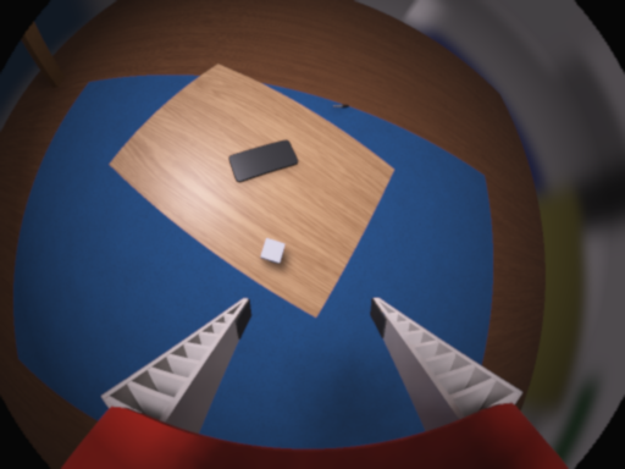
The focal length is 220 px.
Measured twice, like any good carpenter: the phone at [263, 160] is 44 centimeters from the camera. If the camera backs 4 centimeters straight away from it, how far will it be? 48 centimeters
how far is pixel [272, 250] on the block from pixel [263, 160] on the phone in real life approx. 19.8 centimeters
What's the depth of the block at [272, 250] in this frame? approx. 38.4 centimeters
